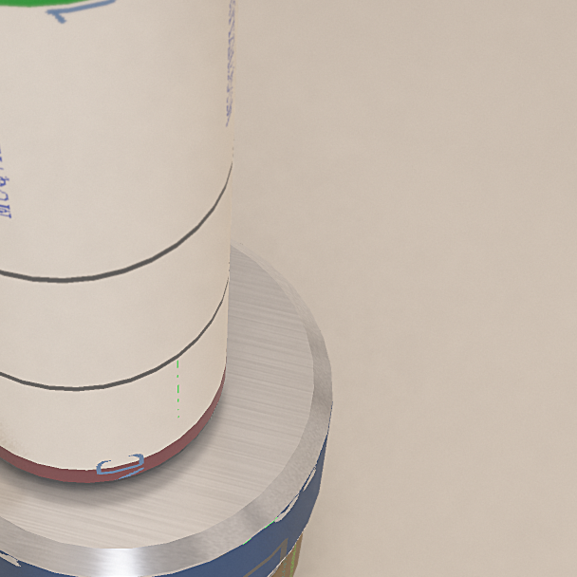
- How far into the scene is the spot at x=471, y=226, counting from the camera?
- Approx. 18.2 in.
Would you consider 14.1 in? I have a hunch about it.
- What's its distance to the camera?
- Approx. 18.2 in.
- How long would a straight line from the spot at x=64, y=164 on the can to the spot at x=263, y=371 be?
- Approx. 4.2 in.
